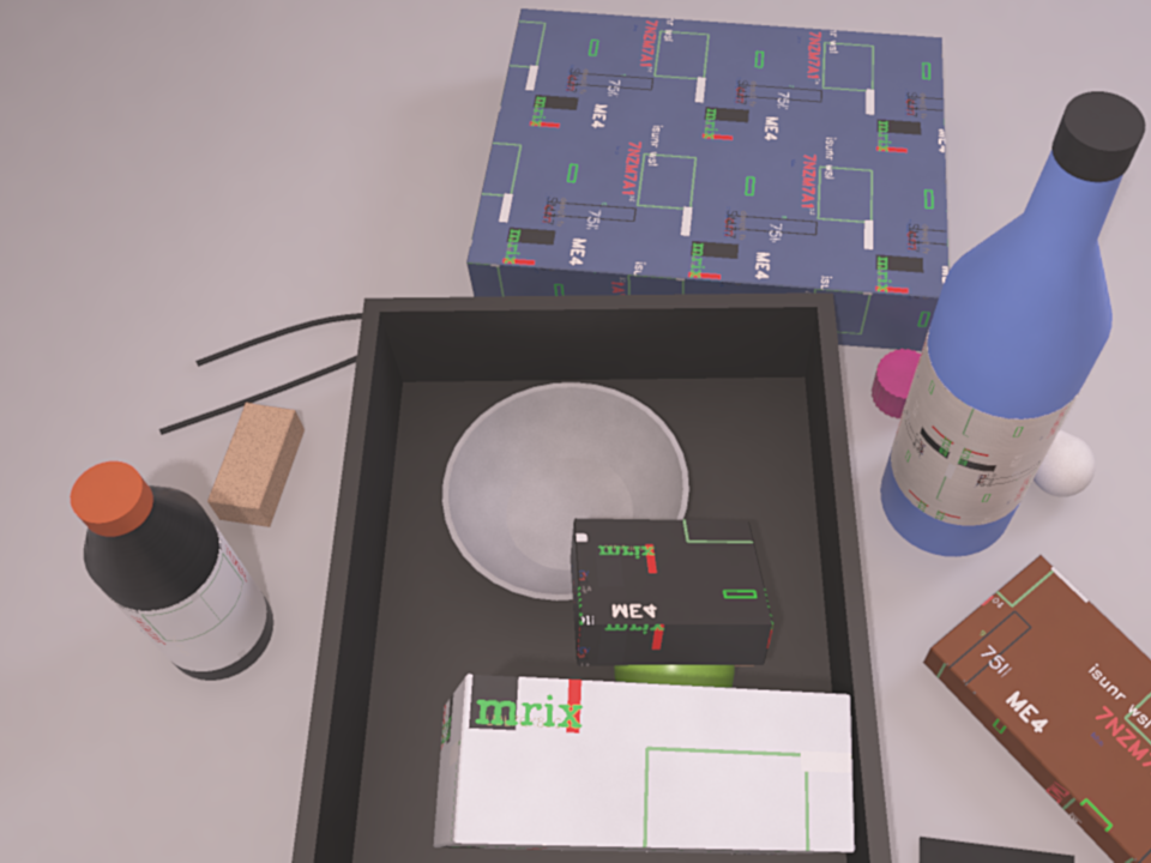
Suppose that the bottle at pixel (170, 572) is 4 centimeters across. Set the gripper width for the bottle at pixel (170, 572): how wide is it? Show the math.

Actual size = 4.0 cm (given)
So the width is 4.0 cm.
